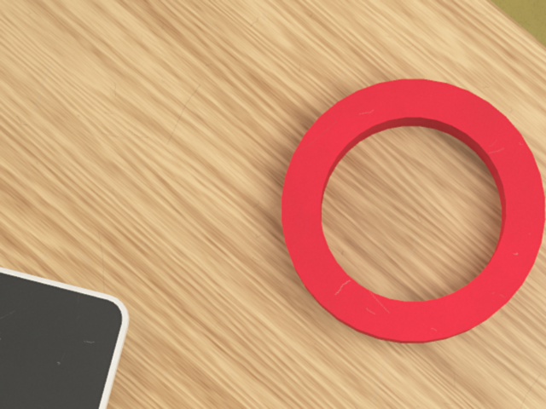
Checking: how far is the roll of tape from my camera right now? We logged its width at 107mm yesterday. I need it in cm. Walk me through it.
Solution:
Actual span ≈ 10.7 cm (as stated)
Edge pixels: (281, 211), (544, 211)
Span in the image = 544 - 281 = 263 px
Focal length ≈ 1930 px
Depth = focal length * actual span / span in the image = 1930 * 10.7 / 263 = 78.5 cm
